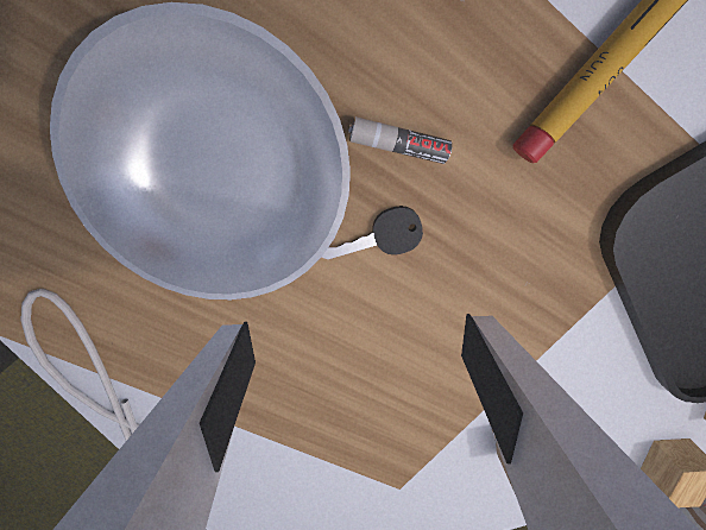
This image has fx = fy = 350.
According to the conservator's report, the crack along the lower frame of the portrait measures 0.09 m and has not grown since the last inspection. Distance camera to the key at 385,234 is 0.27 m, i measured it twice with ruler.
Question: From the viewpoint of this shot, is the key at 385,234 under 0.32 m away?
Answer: Yes.

